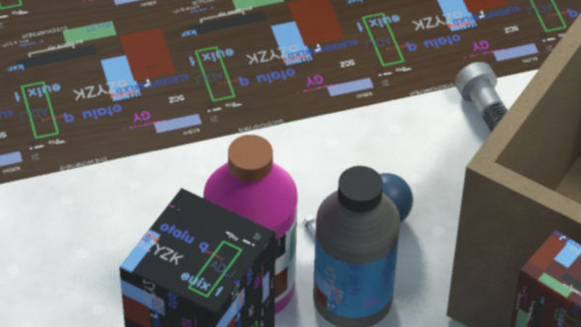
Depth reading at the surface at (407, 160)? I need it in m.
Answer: 1.5 m.
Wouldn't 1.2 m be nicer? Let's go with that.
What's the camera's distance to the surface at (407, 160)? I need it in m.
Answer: 1.5 m.
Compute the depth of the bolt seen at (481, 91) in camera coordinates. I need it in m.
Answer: 1.5 m.
